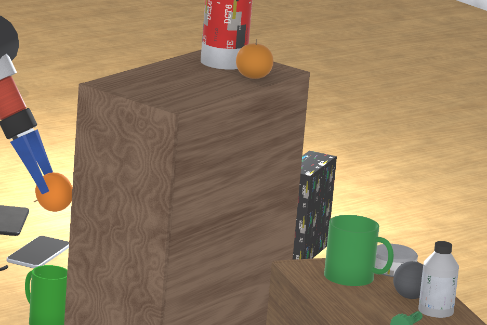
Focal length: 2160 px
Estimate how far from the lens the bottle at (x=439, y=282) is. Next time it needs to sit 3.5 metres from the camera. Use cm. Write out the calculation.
Actual size ~ 13.3 cm
Opposite edges: (435, 316), (444, 241)
Size in the image = sqrt((444 - 435)**2 + (316 - 241)**2) = 76 px
Depth = focal length * actual size / size in the image = 2160 * 13.3 / 76 = 378.0 cm
